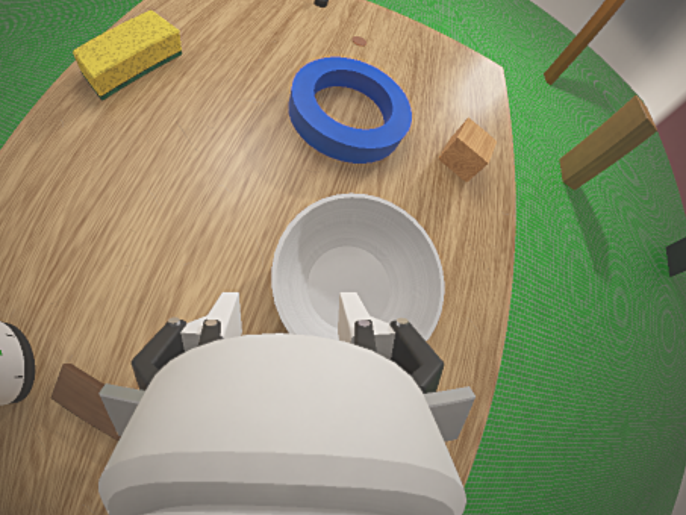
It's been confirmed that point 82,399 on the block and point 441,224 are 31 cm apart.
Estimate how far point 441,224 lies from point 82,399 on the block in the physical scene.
31 cm
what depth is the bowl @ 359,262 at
Approx. 24.4 cm
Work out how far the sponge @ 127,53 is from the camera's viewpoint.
Approx. 20.6 cm
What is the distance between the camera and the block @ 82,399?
Approx. 15 cm
